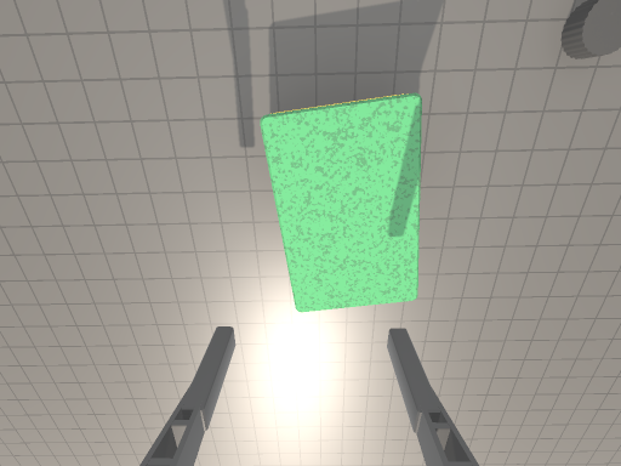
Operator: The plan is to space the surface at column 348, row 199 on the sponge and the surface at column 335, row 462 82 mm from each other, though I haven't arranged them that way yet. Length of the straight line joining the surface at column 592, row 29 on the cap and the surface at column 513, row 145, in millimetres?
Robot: Roughly 49 mm.
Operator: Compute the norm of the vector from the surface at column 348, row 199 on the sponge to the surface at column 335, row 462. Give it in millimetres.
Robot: Roughly 259 mm.
